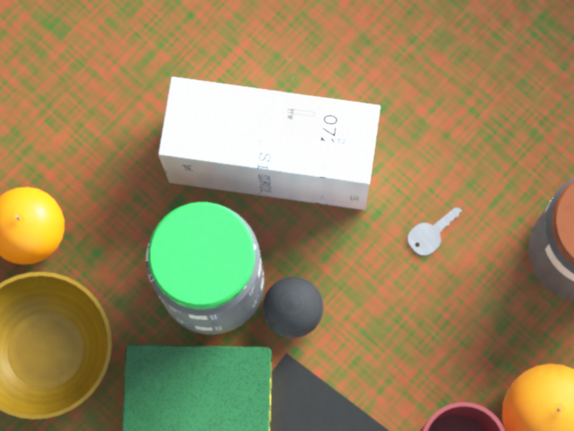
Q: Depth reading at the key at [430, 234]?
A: 133 centimeters.
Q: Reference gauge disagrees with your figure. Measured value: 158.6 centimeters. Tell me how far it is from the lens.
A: 158.6 centimeters.
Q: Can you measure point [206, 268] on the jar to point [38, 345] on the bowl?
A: 23.8 centimeters.
